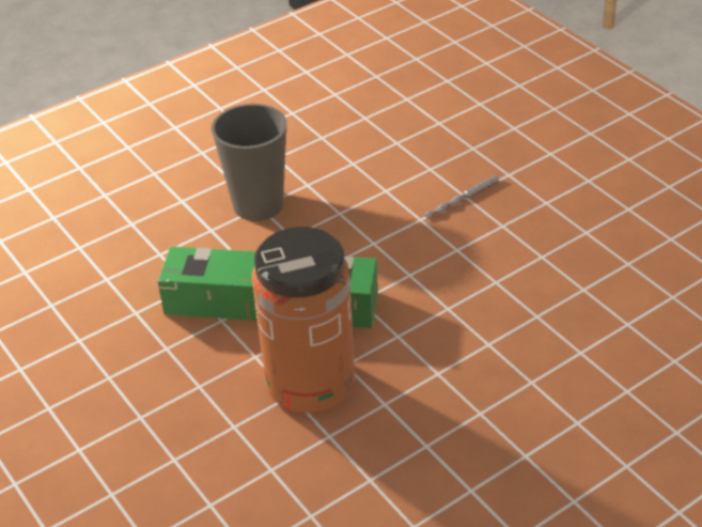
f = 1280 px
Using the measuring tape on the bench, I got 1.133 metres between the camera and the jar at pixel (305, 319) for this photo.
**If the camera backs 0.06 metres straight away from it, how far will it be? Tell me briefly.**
That would be 1.193 metres.

